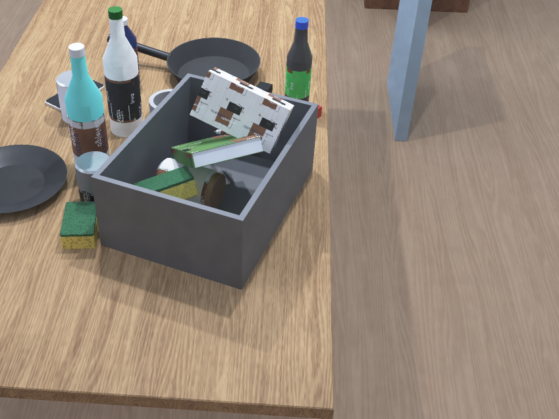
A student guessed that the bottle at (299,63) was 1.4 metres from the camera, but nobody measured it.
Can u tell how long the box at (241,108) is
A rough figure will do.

about 0.2 metres

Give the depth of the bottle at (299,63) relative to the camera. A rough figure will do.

about 1.8 metres

